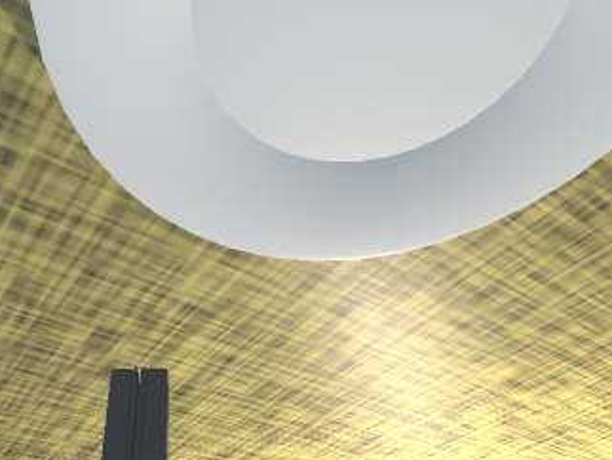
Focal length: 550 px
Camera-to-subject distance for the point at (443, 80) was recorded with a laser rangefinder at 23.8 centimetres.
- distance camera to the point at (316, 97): 23.2 centimetres.
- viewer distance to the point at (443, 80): 23.8 centimetres.
